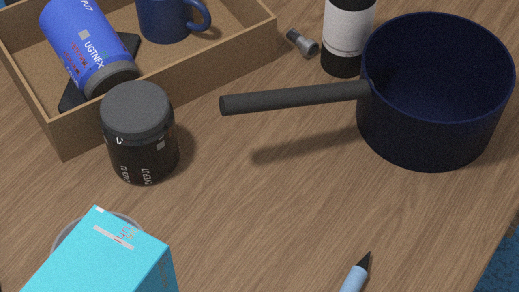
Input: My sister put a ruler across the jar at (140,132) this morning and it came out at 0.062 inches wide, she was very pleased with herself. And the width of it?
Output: About 3 inches, going by the photo. Is 0.062 inches a typo?
